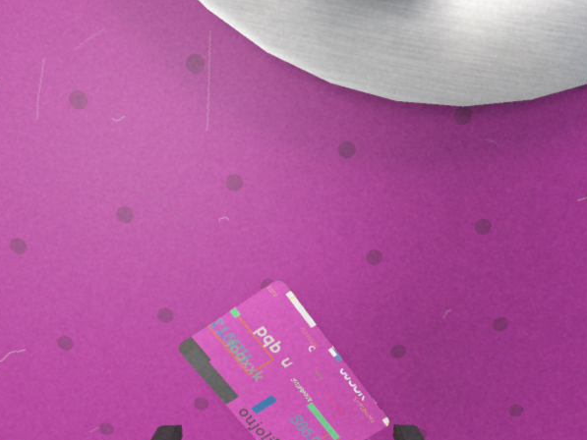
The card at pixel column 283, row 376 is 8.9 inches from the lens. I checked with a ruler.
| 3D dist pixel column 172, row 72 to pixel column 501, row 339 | 8.9 inches |
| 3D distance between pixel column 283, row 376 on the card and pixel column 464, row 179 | 5.8 inches |
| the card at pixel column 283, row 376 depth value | 8.9 inches |
